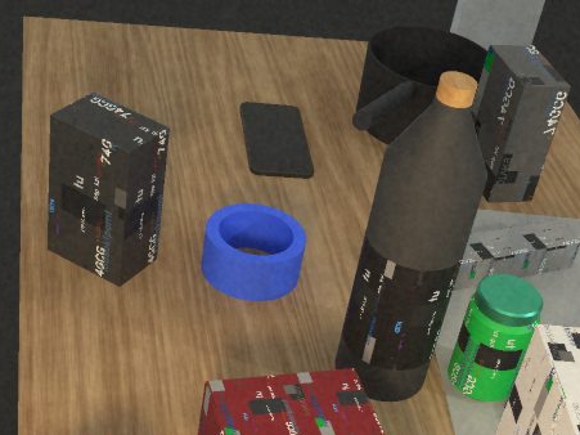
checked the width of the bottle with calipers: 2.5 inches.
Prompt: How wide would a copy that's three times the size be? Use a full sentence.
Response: That comes to 7.5 inches.

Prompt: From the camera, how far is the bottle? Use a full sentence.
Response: Seen from the camera, the bottle lies at a depth of 27.8 inches.

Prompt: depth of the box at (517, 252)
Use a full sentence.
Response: In camera coordinates, the box at (517, 252) has a depth of 35.9 inches.

